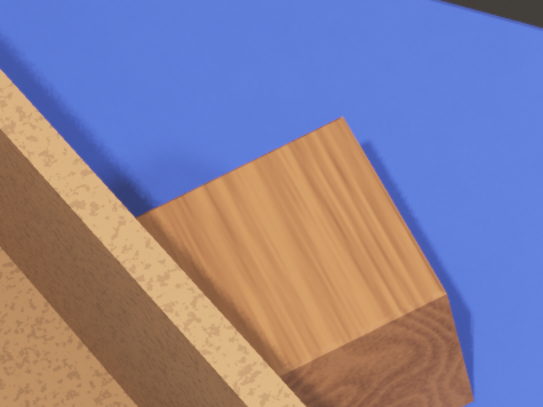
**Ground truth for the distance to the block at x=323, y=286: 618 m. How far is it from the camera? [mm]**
It looks closer to 618 millimeters, so I'd double-check that 618 m.

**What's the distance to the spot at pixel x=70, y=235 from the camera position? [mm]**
584 millimeters

